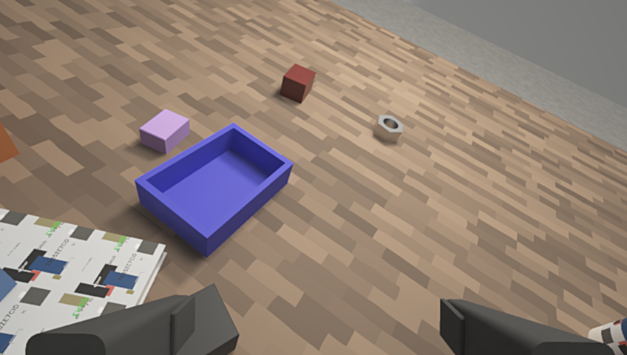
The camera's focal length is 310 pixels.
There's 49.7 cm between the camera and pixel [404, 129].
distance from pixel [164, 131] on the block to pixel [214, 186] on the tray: 8.1 cm
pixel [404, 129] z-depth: 49.7 cm
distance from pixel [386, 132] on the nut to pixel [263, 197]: 22.7 cm
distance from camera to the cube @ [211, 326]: 20.3 cm
